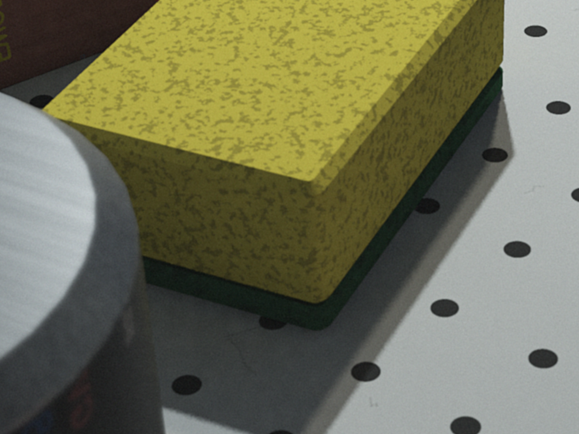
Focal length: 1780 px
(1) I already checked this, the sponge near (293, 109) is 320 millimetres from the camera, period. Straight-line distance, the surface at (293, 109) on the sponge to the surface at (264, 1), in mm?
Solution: 39 millimetres
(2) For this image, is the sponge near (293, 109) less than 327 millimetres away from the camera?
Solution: yes
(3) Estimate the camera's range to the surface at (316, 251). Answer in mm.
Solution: That's 309 millimetres.
